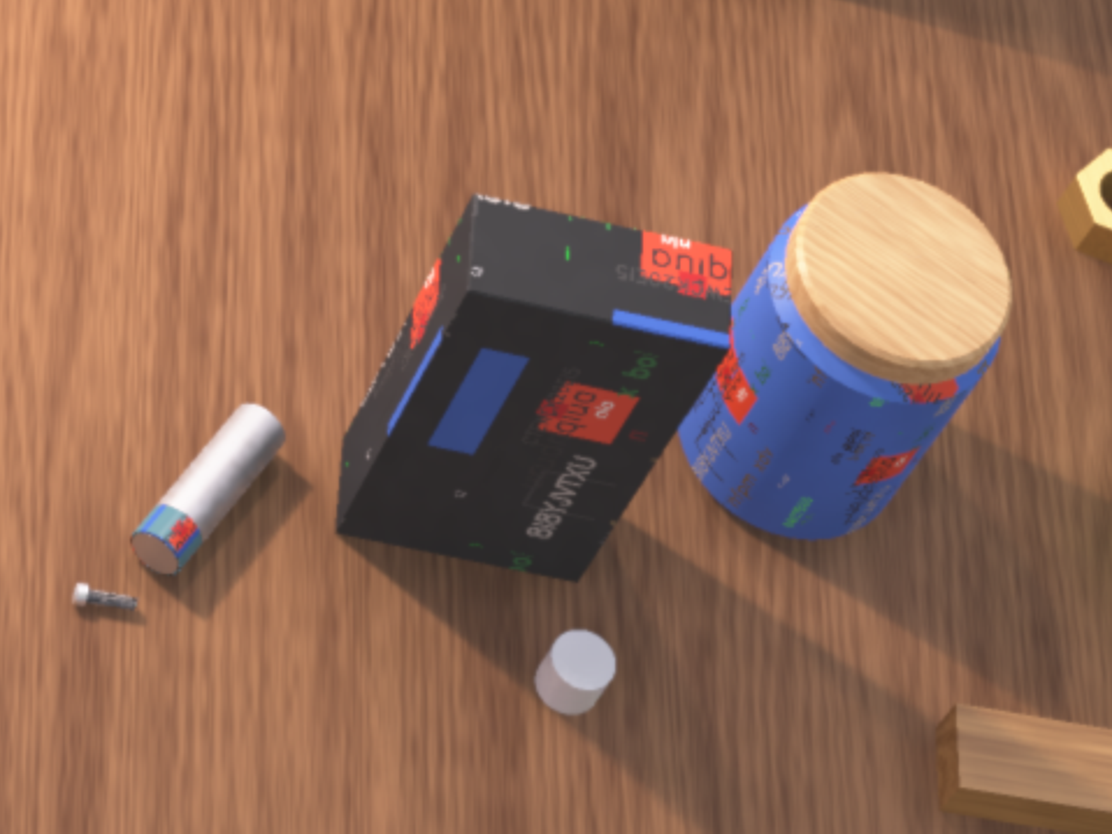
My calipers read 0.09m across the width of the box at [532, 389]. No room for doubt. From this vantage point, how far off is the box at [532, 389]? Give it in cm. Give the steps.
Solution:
True size ~ 9.0 cm (your figure)
Endpoints: (386, 359), (681, 424)
Size in pixels = sqrt((681 - 386)**2 + (424 - 359)**2) = 302 px
Focal length ~ 4420 px
Depth = focal length * true size / size in pixels = 4420 * 9.0 / 302 = 131.7 cm
